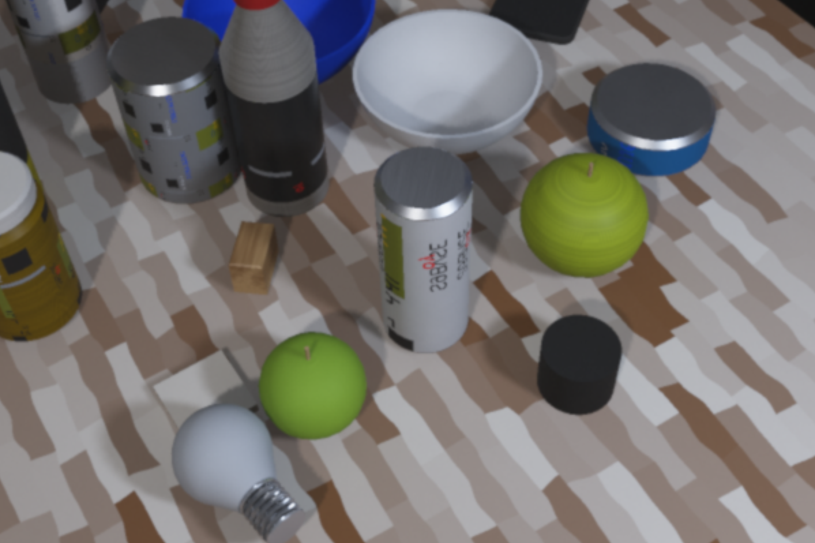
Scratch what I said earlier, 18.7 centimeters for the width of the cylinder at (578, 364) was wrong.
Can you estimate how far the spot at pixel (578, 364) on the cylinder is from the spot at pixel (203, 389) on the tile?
~22.1 centimeters
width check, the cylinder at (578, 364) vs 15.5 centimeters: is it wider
nope
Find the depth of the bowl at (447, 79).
~83.1 centimeters
